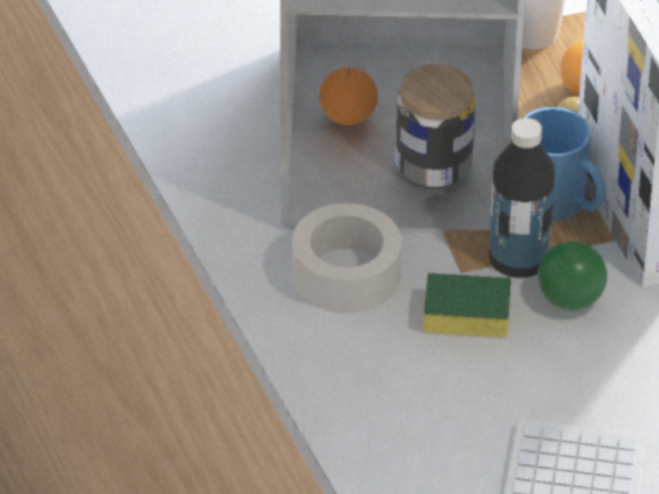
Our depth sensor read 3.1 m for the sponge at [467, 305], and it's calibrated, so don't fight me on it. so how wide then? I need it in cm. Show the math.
Distance from the camera = 310.0 cm (from the question)
Edges: (424, 302), (509, 307)
Apparent size = √((509 - 424)² + (307 - 302)²) = 85 px
Focal length ≈ 3540 px
Physical size = distance from the camera · apparent size / focal length = 310.0 · 85 / 3540 = 7.4 cm
